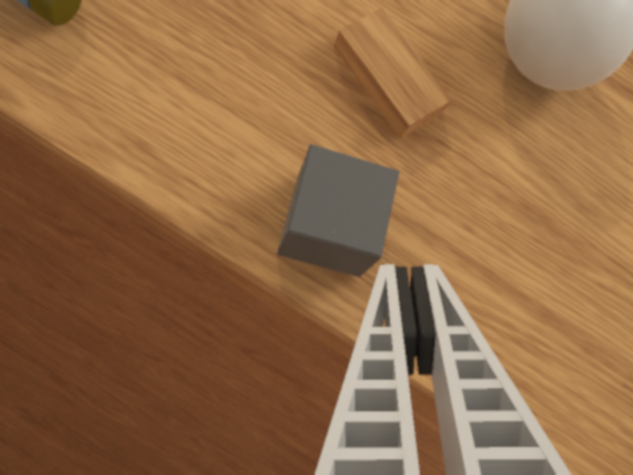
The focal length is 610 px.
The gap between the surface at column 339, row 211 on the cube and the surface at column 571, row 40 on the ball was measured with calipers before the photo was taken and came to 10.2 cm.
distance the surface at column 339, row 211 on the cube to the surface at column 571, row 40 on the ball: 10.2 cm
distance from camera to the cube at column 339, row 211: 18.2 cm
